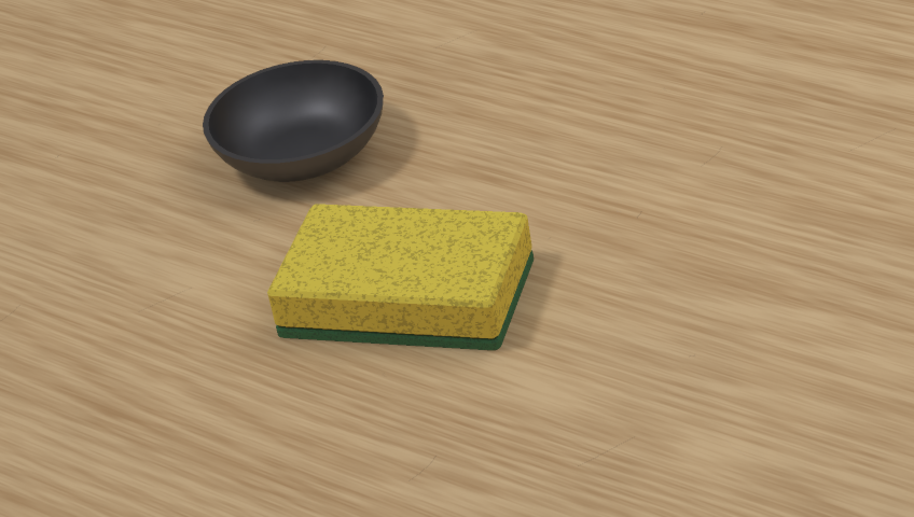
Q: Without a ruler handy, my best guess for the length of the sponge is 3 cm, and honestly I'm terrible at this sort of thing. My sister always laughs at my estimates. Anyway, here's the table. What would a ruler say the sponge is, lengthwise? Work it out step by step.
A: Distance from the camera: about 103.2 cm
Edge pixels: (280, 268), (524, 282)
Span in the image = sqrt((524 - 280)^2 + (282 - 268)^2) = 244 px
Focal length: about 2300 px
True span = distance from the camera * span in the image / focal length = 103.2 * 244 / 2300 = 10.9 cm
